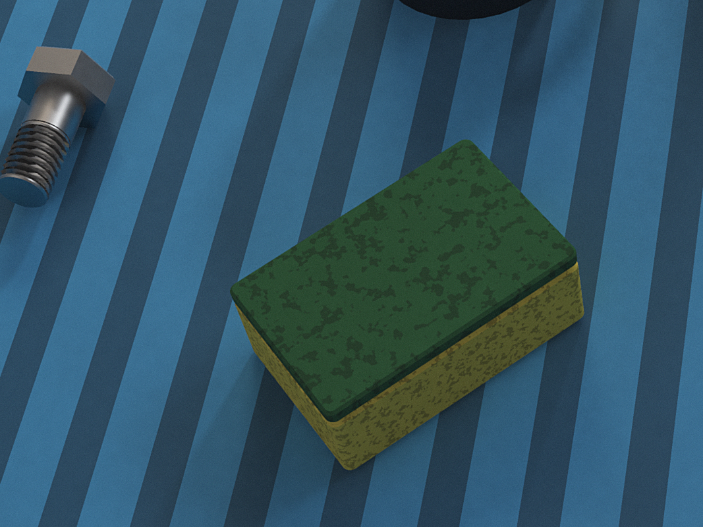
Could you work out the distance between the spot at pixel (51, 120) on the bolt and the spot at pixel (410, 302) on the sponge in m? 0.167
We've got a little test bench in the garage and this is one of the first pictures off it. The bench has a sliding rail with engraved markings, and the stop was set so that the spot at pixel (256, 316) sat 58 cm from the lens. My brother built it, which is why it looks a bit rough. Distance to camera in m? 0.58
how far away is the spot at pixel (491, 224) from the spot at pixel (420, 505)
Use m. 0.091
